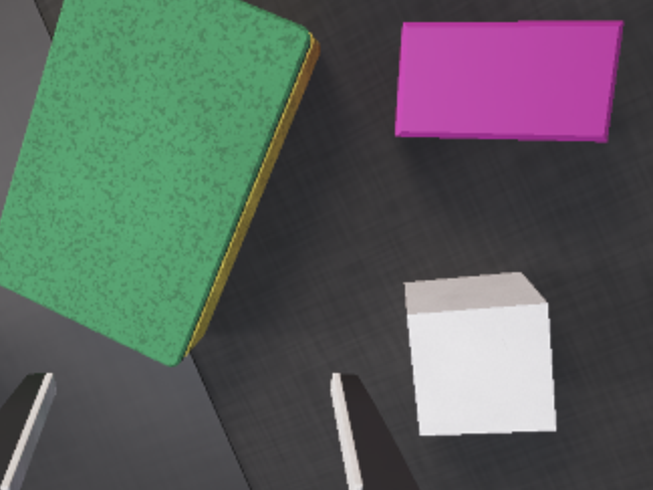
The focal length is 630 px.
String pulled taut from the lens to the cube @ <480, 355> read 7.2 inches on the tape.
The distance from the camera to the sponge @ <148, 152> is 7.3 inches.
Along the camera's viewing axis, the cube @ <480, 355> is 7.2 inches out.
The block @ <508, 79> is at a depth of 6.6 inches.
